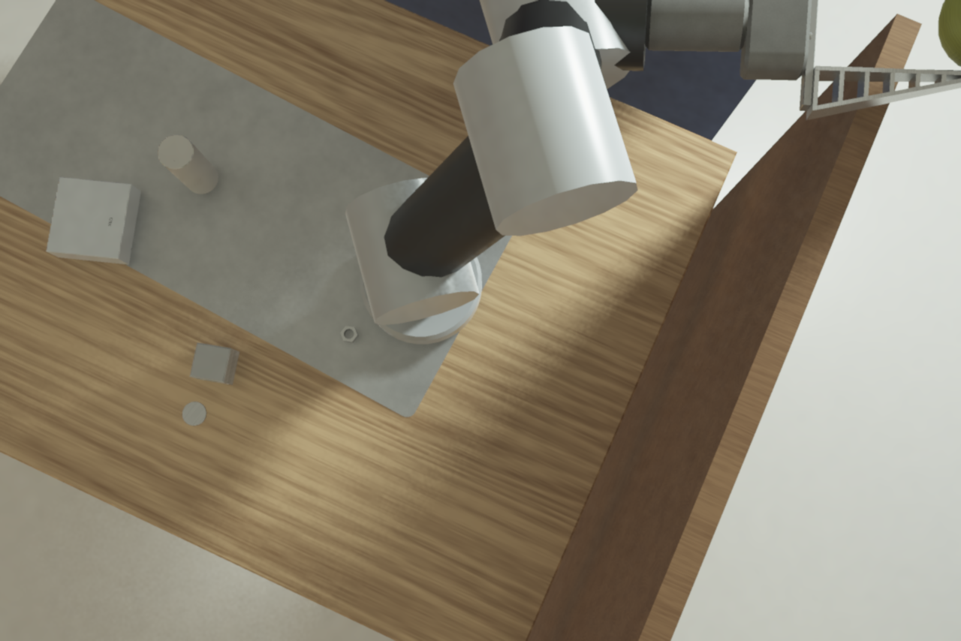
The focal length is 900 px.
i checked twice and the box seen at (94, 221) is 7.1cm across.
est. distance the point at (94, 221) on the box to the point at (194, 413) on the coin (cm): 19.5
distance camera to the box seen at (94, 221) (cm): 81
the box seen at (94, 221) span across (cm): 7.1
